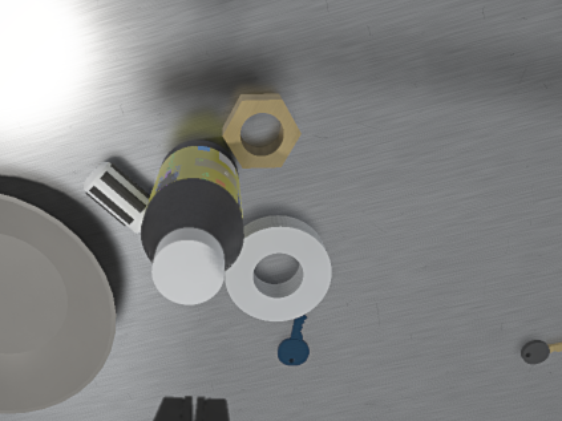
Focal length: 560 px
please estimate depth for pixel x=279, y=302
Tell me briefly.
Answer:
Looks like 0.361 meters.
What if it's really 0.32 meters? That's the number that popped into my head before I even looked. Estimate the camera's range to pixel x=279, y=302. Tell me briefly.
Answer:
Depth: 0.361 meters.
